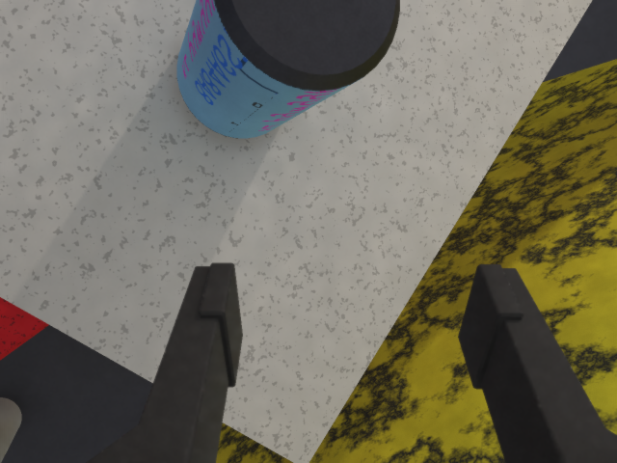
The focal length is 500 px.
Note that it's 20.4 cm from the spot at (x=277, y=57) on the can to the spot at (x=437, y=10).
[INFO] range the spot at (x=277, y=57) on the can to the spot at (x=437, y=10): 20.4 cm
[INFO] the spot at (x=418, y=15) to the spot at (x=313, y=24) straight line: 18 cm
